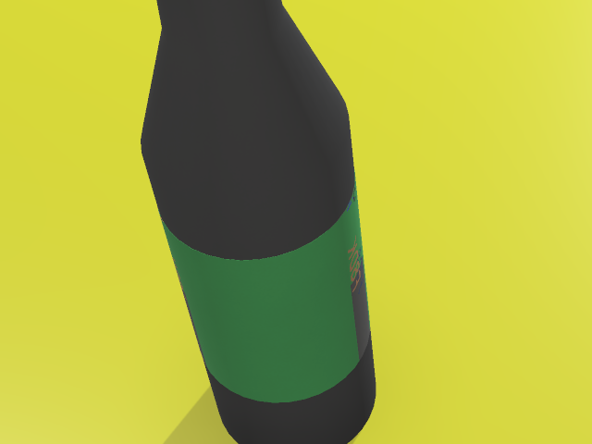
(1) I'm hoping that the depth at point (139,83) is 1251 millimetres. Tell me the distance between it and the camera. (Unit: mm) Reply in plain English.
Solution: Relative to the camera, point (139,83) sits at a depth of 555 millimetres.
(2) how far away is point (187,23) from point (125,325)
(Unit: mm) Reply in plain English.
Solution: The vector from point (125,325) to point (187,23) has a length of 204 millimetres.
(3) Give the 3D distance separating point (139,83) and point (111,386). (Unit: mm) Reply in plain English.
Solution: The vector from point (139,83) to point (111,386) has a length of 174 millimetres.
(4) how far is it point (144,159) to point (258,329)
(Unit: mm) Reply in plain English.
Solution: From point (144,159) to point (258,329) it is 65 millimetres.
